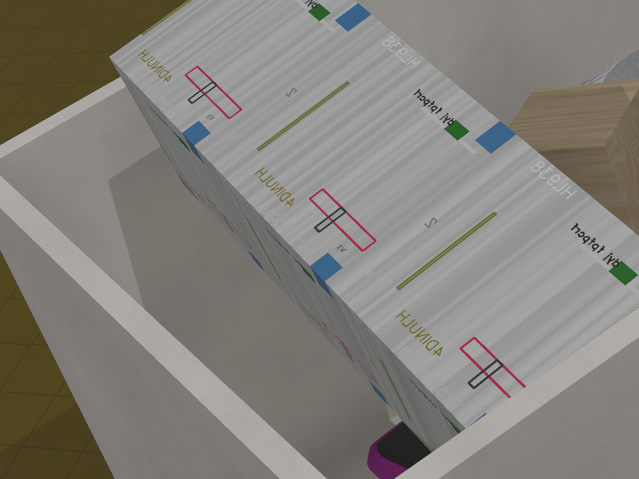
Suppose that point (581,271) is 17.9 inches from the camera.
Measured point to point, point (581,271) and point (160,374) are 5 inches apart.
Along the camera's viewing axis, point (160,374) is 19.2 inches out.
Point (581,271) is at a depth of 17.9 inches.
